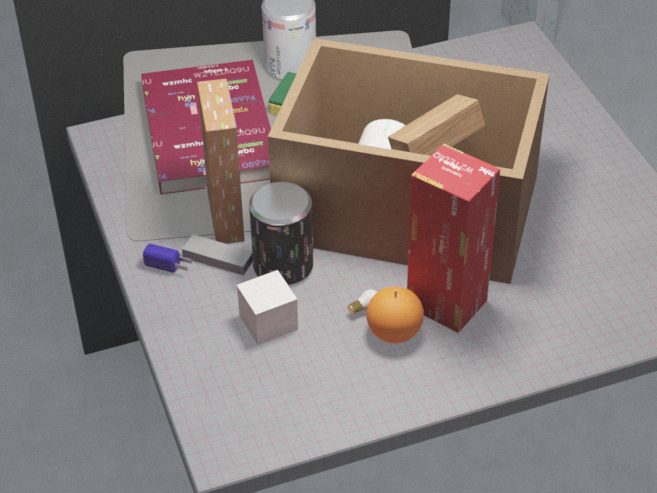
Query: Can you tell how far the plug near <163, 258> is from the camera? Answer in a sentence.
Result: In camera coordinates, the plug near <163, 258> has a depth of 1.7 m.
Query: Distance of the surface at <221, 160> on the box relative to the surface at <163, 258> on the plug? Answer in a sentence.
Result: Taking depth into account, the surface at <163, 258> on the plug and the surface at <221, 160> on the box are 0.14 m apart.
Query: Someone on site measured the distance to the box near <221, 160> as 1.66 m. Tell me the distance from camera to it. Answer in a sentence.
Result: Seen from the camera, the box near <221, 160> lies at a depth of 1.66 m.
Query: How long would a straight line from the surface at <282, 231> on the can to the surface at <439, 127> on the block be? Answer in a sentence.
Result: Measured in 3D, the distance from the surface at <282, 231> on the can to the surface at <439, 127> on the block is 0.23 m.
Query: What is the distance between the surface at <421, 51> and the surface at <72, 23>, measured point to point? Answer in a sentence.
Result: The 3D distance between the surface at <421, 51> and the surface at <72, 23> comes to 0.56 m.
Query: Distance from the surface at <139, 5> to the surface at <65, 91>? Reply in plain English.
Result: Straight-line distance, the surface at <65, 91> to the surface at <139, 5>: 0.19 m.
